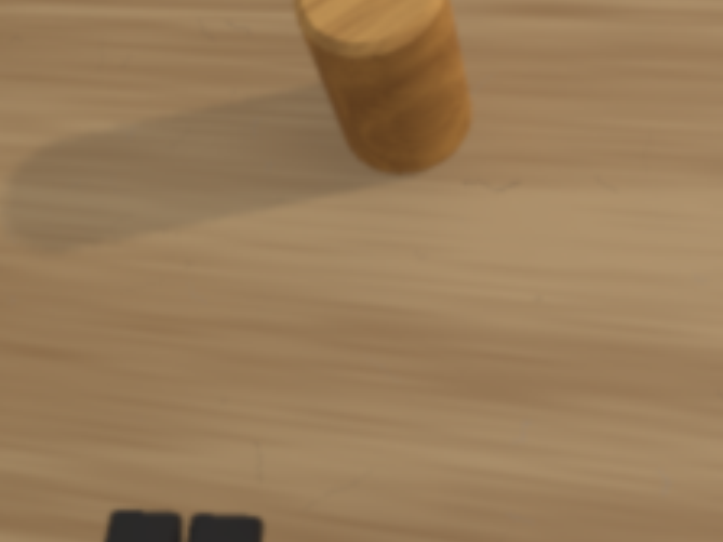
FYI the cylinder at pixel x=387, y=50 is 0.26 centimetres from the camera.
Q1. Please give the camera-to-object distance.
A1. Roughly 17.4 centimetres. The 0.26 centimetres figure must have the wrong number or unit.

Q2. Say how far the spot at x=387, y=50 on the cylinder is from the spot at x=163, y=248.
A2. 5.9 centimetres

